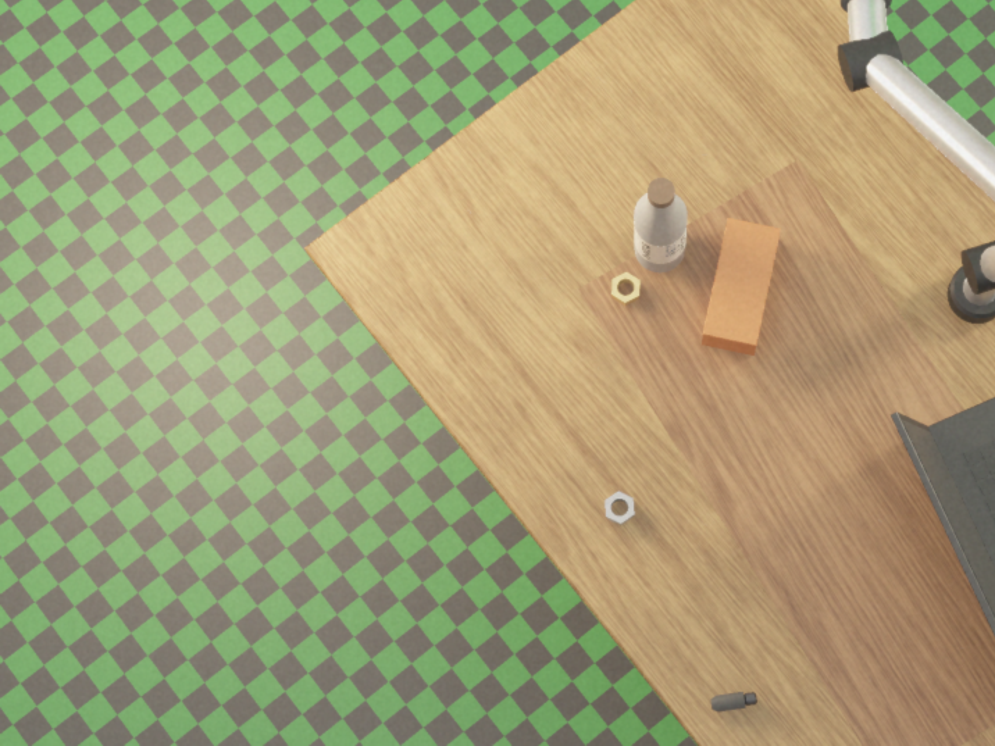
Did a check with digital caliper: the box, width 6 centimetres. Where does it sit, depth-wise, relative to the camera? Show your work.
True span: about 6.0 cm, as given
Opposite edges: (715, 281), (767, 292)
Span in pixels = sqrt((767 - 715)^2 + (292 - 281)^2) = 53 px
Focal length: about 2290 px
Depth = focal length * true span / span in pixels = 2290 * 6.0 / 53 = 259.2 cm
